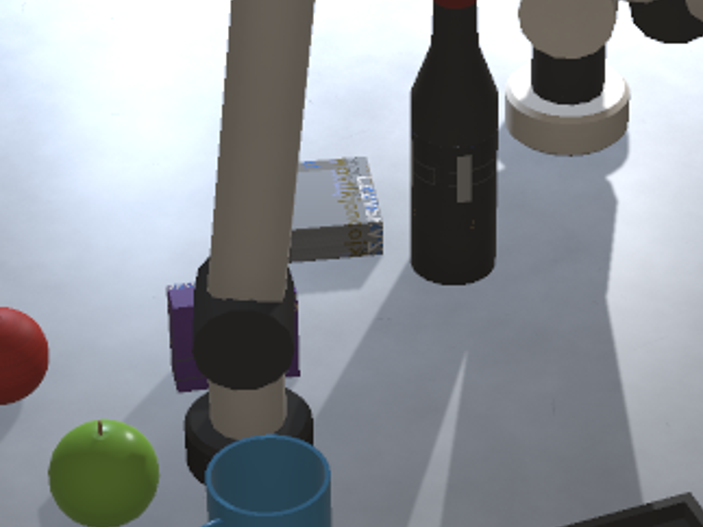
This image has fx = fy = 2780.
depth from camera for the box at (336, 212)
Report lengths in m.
About 1.95 metres from the camera.

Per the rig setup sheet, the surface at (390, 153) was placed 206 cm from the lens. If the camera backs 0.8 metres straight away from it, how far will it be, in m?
That comes to 2.86 metres.

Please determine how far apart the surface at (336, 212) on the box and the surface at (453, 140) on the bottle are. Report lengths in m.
It comes to 0.13 metres.

